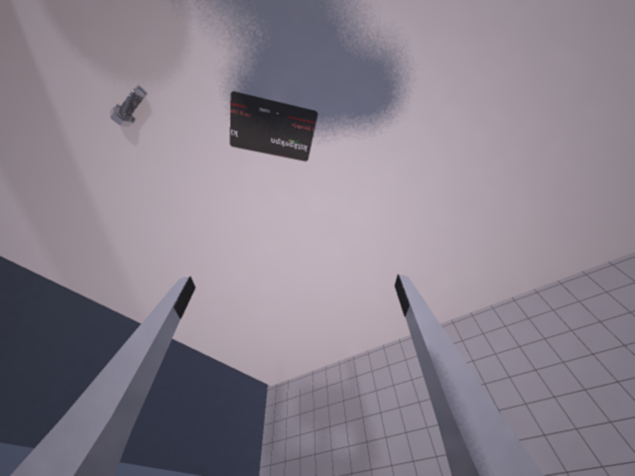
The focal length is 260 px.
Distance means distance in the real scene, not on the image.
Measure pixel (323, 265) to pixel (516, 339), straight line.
It comes to 346 millimetres.
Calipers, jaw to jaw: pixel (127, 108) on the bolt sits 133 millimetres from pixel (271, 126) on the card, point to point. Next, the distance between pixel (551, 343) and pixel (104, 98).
It comes to 659 millimetres.
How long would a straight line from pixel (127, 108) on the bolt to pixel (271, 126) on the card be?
It's 133 millimetres.
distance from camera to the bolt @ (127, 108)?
242 millimetres.
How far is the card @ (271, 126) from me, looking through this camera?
It's 268 millimetres away.
